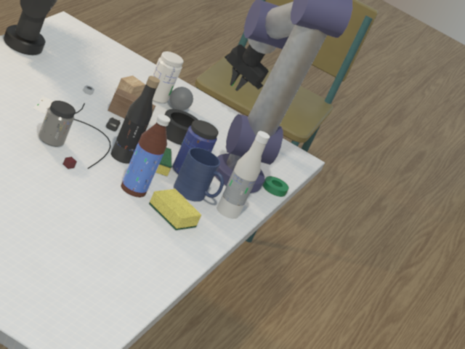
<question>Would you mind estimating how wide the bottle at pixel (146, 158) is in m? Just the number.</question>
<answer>0.06</answer>
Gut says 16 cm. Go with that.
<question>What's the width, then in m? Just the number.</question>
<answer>0.06</answer>
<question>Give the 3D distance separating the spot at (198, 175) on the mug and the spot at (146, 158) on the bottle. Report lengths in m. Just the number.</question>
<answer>0.17</answer>
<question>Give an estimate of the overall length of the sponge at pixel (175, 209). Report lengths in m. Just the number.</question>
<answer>0.12</answer>
